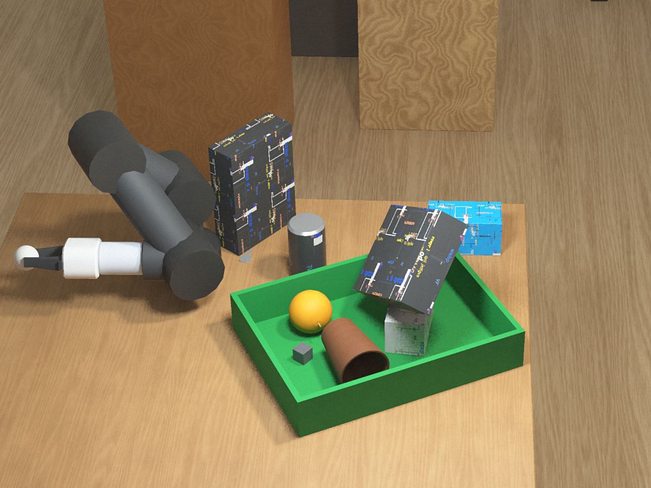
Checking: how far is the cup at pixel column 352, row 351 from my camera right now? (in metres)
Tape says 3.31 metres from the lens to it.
3.31

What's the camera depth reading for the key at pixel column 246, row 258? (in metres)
3.78

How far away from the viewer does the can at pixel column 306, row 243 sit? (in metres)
3.59

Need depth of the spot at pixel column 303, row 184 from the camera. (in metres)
5.6

